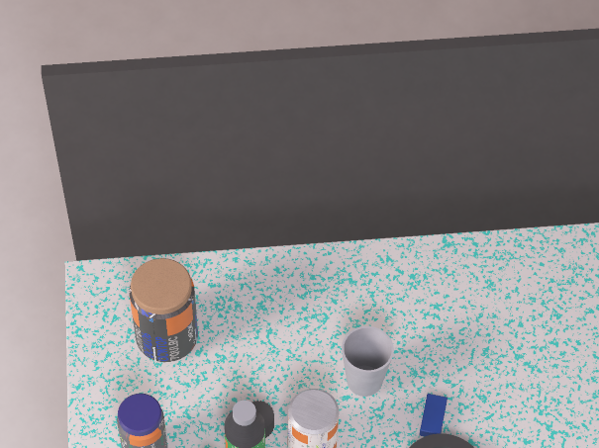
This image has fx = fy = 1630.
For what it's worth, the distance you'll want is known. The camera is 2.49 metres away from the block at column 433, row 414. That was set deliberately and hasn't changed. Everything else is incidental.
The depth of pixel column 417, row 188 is 2.96 metres.
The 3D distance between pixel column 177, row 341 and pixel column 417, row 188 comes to 0.66 metres.
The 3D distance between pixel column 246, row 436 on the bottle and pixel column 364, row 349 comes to 0.27 metres.
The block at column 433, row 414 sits 2.49 metres from the camera.
